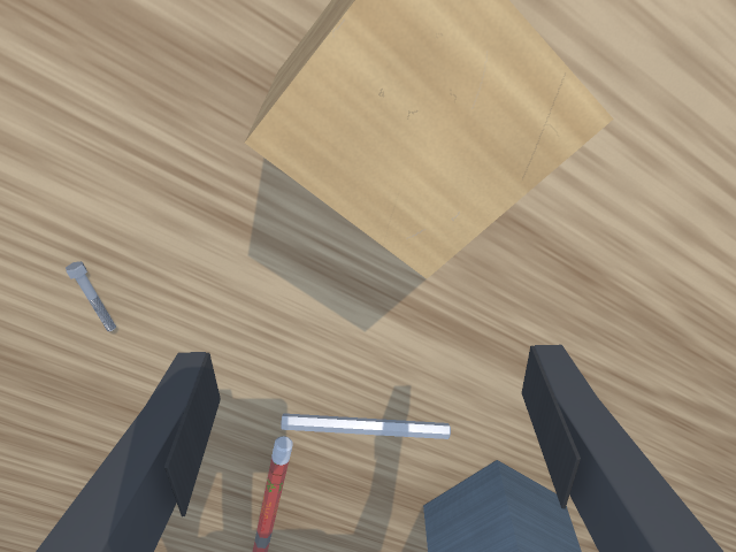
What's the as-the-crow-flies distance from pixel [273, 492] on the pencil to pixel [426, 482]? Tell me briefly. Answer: Just about 8 centimeters.
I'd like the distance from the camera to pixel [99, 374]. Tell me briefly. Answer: Somewhere near 24 centimeters.
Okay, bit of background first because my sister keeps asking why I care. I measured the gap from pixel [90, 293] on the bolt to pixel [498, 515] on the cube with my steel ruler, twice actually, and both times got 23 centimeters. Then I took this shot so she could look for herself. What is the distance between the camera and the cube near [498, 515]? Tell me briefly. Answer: 28 centimeters.
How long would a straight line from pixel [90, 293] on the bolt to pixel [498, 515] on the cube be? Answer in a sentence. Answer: You said it's 23 centimeters.
